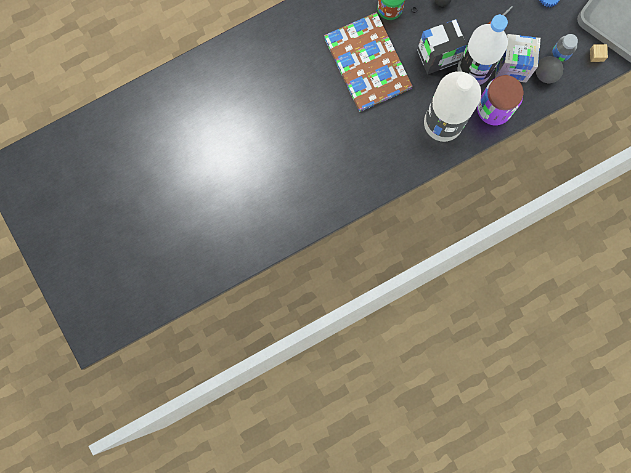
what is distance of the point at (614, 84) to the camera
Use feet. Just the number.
9.6
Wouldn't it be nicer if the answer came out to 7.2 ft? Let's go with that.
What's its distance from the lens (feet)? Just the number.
9.6
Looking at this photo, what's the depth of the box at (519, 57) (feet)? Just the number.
6.8
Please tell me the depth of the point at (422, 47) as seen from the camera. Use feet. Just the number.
7
